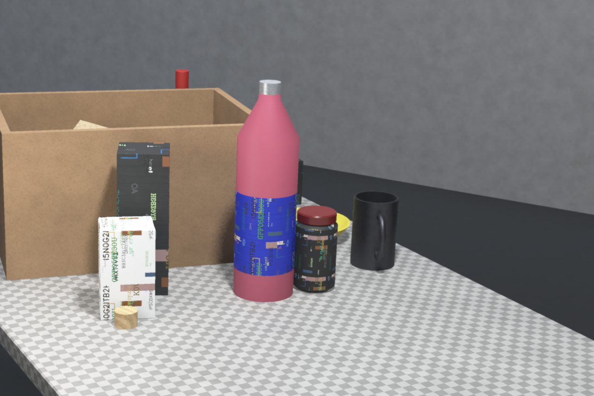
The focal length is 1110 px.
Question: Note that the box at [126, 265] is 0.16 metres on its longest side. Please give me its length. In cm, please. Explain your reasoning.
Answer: Physical span ~ 16.0 cm (given)
There's nothing to calculate: the length is 16.0 cm.
